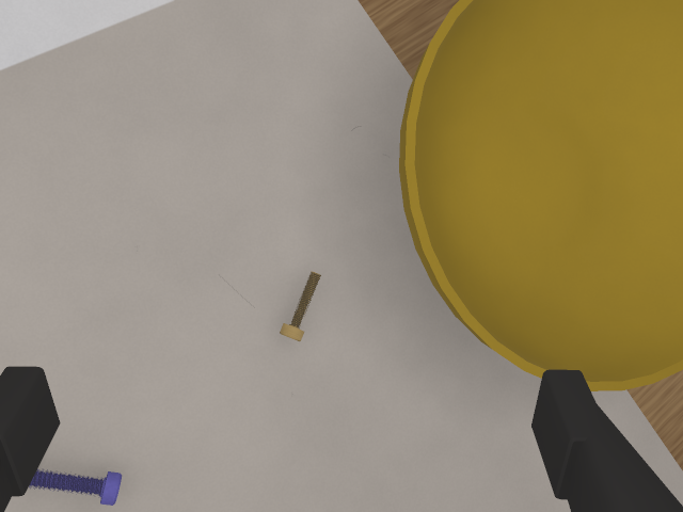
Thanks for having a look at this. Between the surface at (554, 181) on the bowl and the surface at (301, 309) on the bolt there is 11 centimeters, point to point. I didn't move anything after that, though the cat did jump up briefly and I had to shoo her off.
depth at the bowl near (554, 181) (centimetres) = 24
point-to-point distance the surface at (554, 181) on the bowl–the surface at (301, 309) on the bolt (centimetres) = 11
